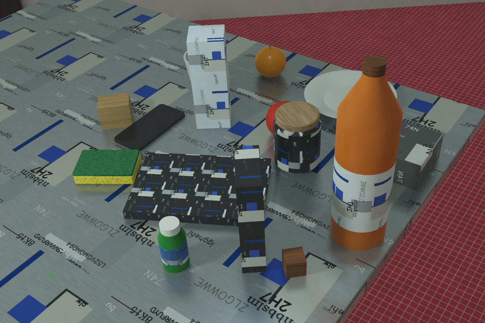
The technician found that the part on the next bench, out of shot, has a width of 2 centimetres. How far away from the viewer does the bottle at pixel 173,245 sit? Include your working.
Physical size ≈ 4.2 cm
Opposite edges: (159, 247), (187, 241)
Size in pixels = √((187 - 159)² + (247 - 241)²) = 29 px
Focal length ≈ 590 px
Distance = focal length × physical size / size in pixels = 590 × 4.2 / 29 = 85.4 cm
